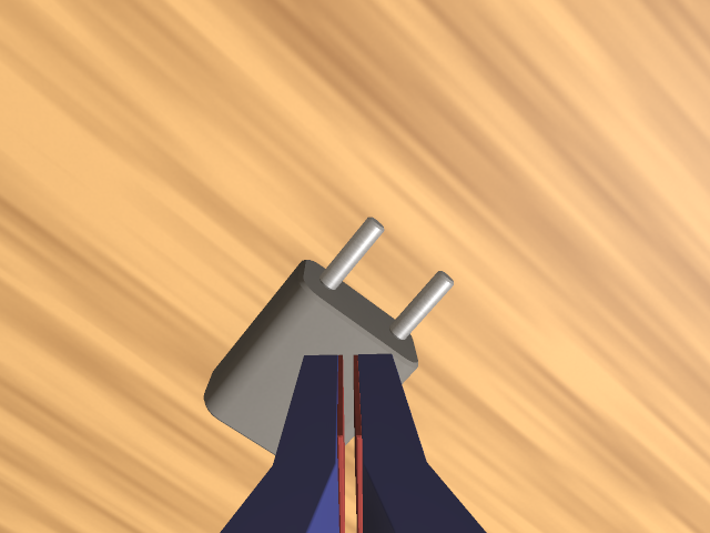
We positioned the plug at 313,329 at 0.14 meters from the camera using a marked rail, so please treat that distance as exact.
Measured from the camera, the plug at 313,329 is 0.14 meters away.
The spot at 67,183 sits 0.15 meters from the camera.
